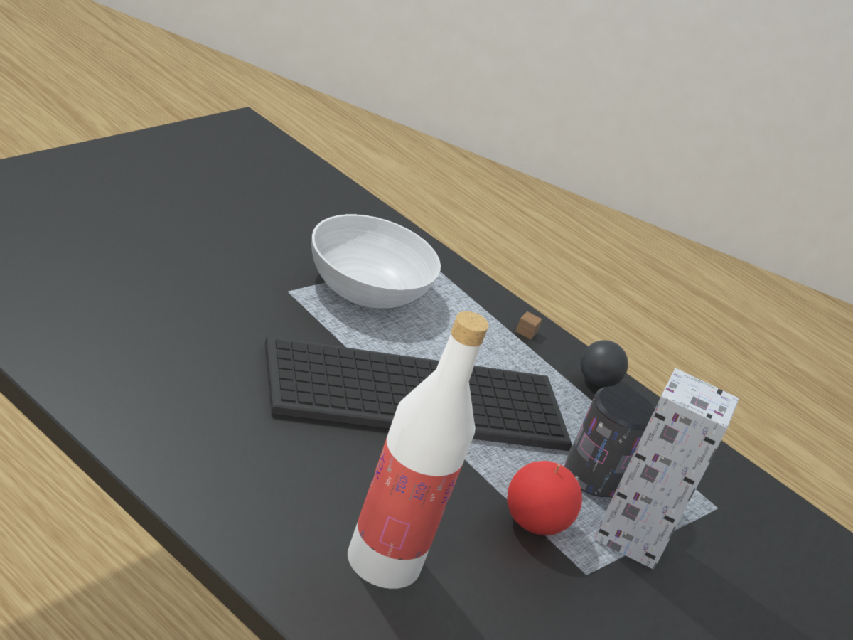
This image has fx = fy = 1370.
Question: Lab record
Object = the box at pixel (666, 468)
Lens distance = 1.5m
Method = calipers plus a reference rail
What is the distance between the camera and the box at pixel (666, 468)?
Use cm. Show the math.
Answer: Distance from the camera = 150.0 cm, as given
So the depth is 150.0 cm.
